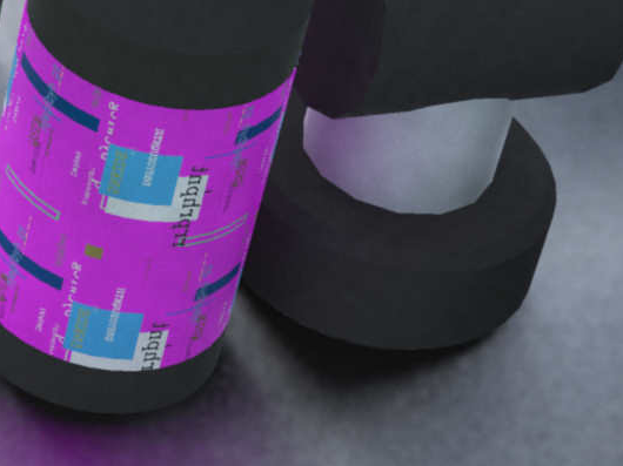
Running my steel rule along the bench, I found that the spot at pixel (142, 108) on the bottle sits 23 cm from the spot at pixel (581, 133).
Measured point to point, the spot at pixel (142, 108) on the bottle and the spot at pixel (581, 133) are 23 cm apart.
